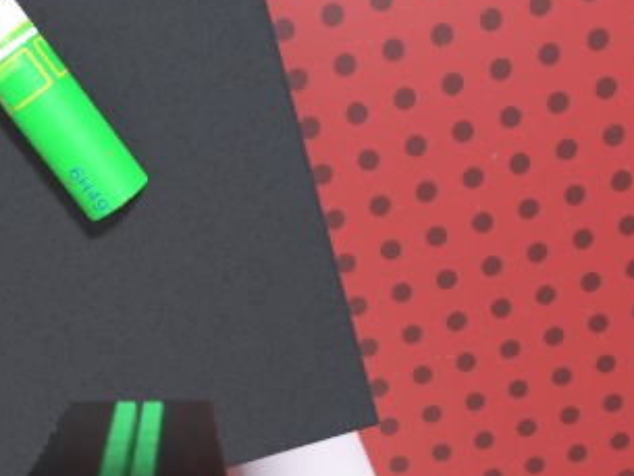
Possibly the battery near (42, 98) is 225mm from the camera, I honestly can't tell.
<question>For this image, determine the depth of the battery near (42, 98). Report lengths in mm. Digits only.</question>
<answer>280</answer>
